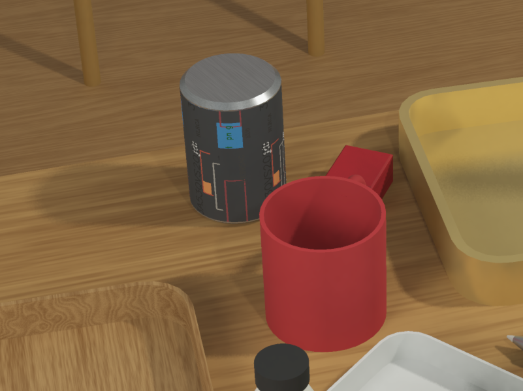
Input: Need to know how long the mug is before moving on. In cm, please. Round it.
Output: 12 centimeters or so.
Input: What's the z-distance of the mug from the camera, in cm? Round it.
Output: Maybe 119 centimeters.
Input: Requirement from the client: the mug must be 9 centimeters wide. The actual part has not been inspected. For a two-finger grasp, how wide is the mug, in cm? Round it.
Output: The mug: about 8 centimeters.
